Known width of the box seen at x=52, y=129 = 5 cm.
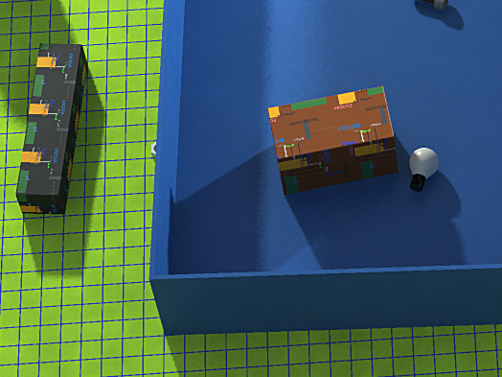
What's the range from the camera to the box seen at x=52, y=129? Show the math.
Real size: about 5.0 cm (as stated)
Edges: (27, 124), (77, 132)
Size in the image = sqrt((77 - 27)^2 + (132 - 124)^2) = 51 px
Focal length: about 2840 px
Distance from the camera = focal length * real size / size in the image = 2840 * 5.0 / 51 = 278.4 cm
